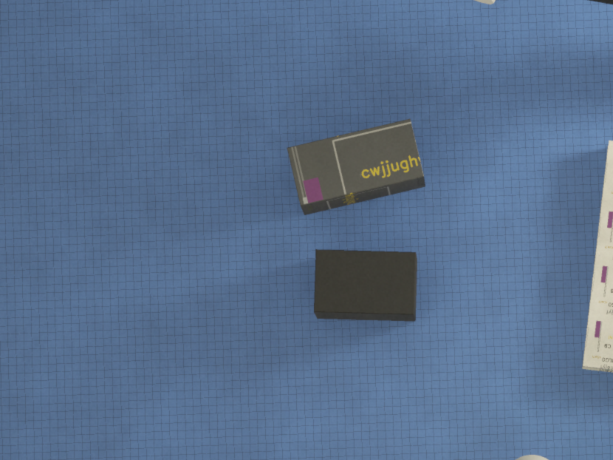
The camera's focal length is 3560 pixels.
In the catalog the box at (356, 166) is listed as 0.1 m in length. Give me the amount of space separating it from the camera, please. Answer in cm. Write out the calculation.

Actual size ≈ 10.0 cm (your figure)
Edges: (294, 181), (417, 152)
Size in pixels = √((417 - 294)² + (181 - 152)²) = 126 px
Depth = focal length × actual size / size in pixels = 3560 × 10.0 / 126 = 282.5 cm
